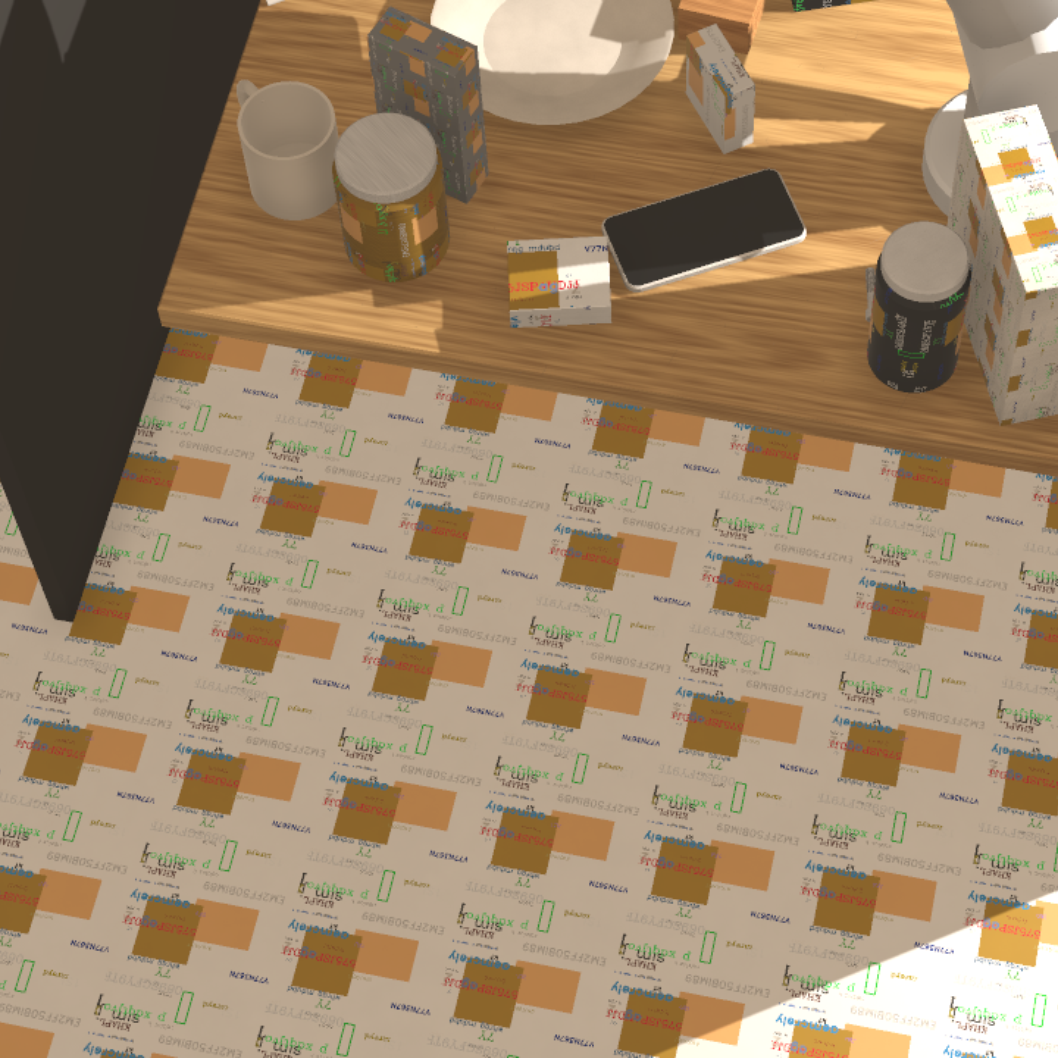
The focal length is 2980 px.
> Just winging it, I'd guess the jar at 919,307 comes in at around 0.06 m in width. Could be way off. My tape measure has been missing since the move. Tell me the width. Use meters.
0.07 m.
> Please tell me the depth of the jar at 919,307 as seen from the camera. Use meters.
2.29 m.
